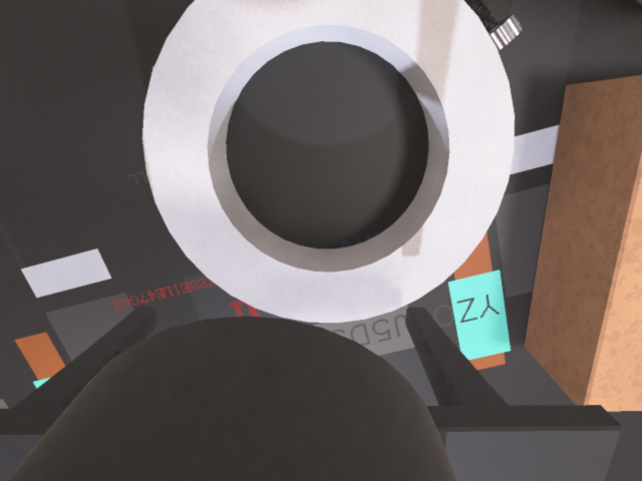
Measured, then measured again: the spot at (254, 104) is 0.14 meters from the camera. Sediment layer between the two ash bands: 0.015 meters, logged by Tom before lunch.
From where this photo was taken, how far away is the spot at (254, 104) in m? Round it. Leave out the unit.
0.14
